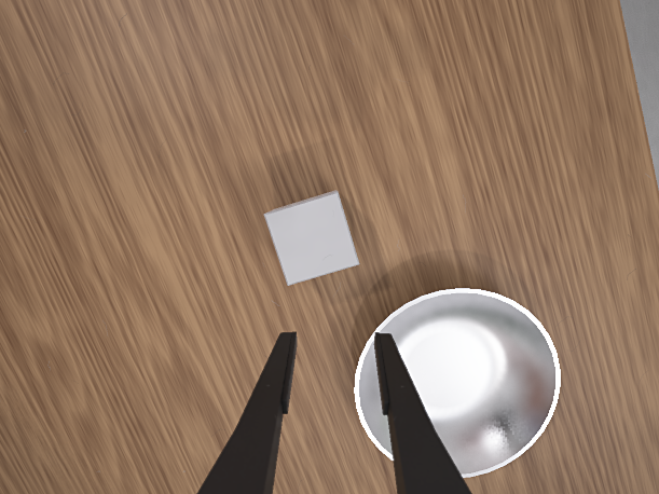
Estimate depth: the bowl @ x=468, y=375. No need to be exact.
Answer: 28 centimetres.
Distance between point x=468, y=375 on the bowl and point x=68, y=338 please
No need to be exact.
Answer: 30 centimetres.
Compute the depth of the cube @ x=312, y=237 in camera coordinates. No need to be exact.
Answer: 22 centimetres.
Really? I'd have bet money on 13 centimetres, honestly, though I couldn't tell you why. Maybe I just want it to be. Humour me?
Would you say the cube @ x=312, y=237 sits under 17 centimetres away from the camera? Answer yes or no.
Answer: No.
